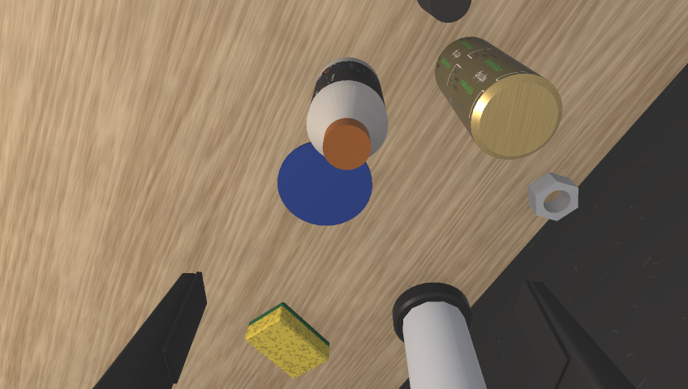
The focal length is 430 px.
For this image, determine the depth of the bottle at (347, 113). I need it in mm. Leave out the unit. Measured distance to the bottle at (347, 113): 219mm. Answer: 219
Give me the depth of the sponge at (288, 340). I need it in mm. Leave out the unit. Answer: 393
